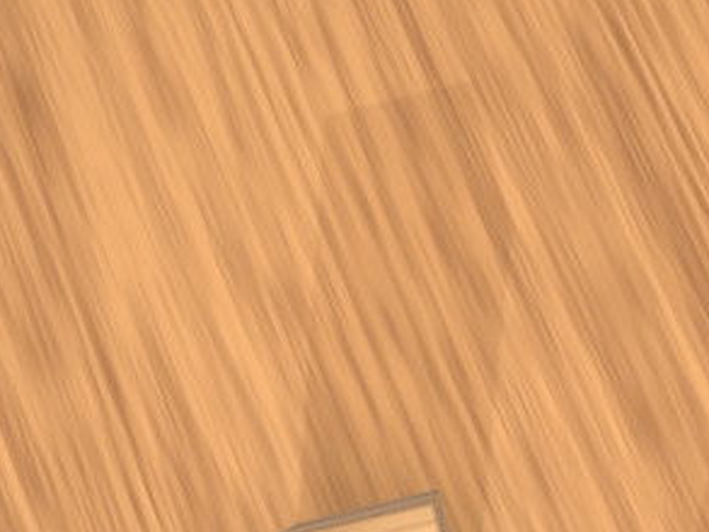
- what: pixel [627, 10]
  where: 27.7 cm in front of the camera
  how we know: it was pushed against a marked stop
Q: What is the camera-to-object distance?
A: 27.7 cm.
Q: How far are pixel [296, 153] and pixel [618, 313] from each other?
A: 11.9 cm.
